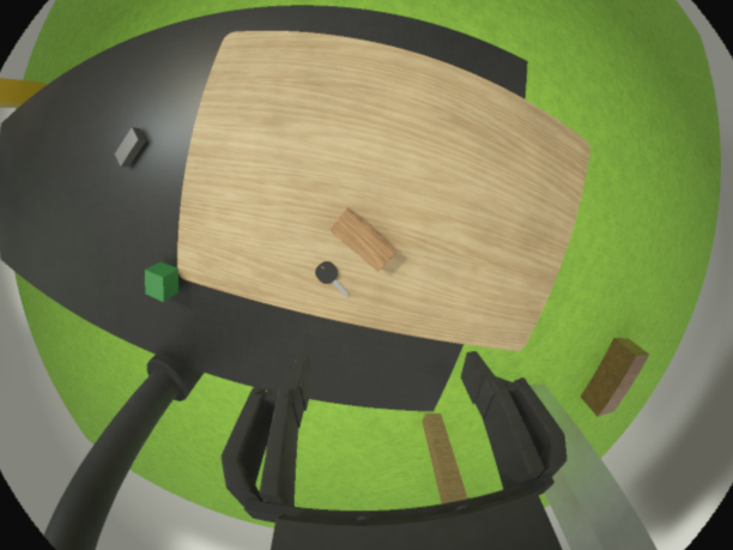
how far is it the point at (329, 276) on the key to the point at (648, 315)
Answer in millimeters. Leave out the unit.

2810

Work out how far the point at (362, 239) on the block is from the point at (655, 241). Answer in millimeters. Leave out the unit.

2431

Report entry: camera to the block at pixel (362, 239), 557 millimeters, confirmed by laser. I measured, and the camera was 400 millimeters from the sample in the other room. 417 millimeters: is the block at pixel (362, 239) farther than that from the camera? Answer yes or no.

Yes

